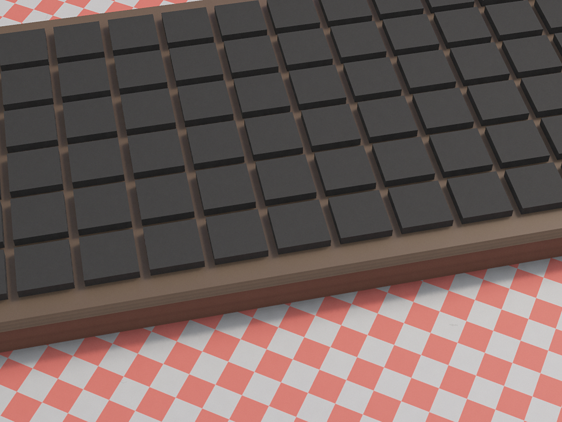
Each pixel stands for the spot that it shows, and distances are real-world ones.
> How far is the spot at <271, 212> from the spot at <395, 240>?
1.5 inches
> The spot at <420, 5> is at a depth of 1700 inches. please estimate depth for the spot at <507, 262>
13.4 inches
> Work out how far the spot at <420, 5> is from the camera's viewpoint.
It looks closer to 15.6 inches, so I'd double-check that 1700 inches.
